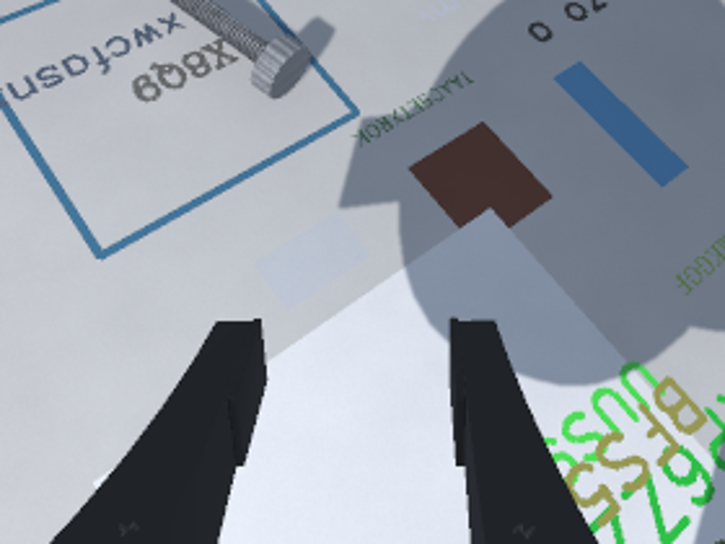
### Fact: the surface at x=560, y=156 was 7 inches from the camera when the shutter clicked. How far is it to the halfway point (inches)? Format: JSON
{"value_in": 3.5}

